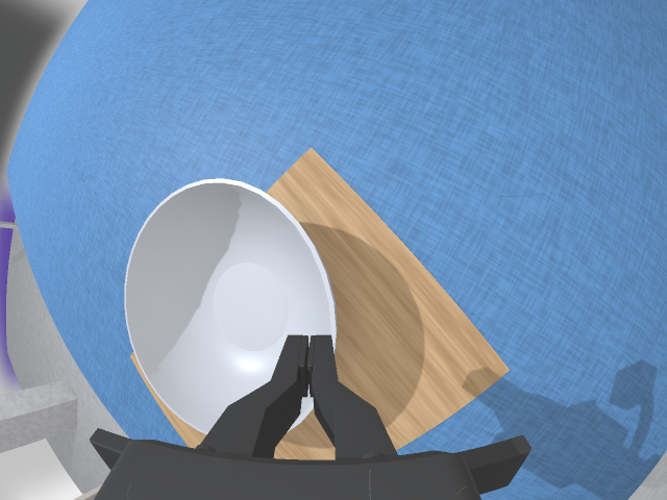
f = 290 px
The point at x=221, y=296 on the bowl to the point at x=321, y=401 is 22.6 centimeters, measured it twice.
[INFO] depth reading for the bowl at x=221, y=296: 28.5 centimeters
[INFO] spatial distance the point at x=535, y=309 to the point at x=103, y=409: 284.8 centimeters
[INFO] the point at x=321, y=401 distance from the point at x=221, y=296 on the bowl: 22.6 centimeters
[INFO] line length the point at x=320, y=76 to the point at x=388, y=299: 23.7 centimeters
